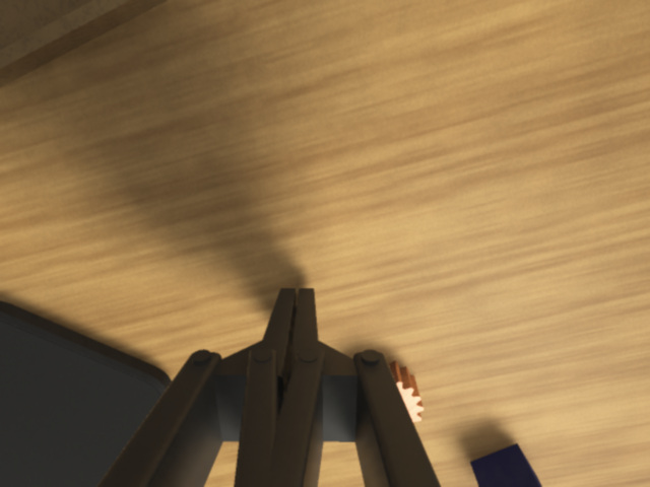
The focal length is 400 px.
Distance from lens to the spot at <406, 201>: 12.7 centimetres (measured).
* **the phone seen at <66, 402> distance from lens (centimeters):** 15
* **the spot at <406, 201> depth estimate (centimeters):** 12.7
